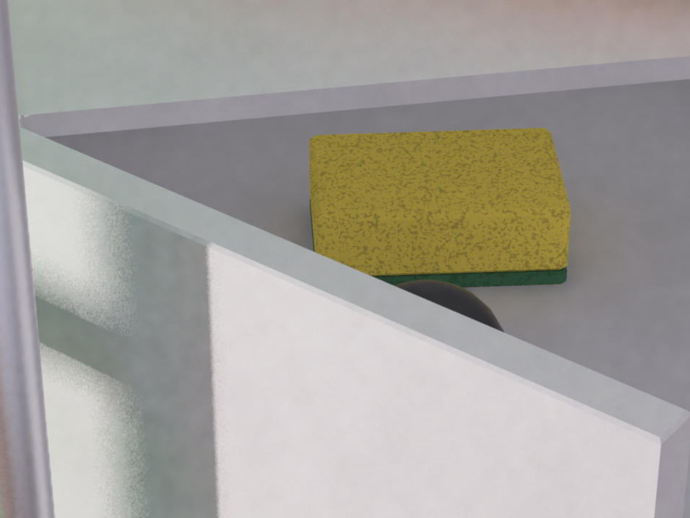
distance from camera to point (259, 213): 92.8 cm
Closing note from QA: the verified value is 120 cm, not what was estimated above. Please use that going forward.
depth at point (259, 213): 120 cm
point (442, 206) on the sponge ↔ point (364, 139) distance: 7.2 cm
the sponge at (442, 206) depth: 112.4 cm
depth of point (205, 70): 84.1 cm
